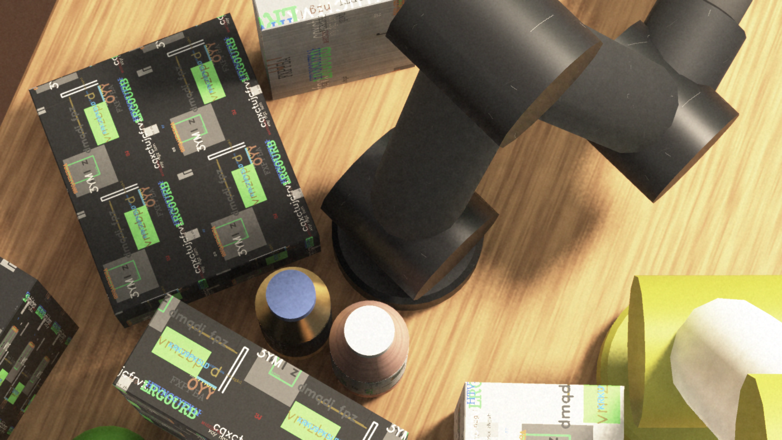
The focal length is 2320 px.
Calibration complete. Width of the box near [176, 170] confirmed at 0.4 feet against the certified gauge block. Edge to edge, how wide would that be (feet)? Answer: The stated value is 0.4 feet.
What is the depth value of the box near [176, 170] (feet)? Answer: 4.3 feet.
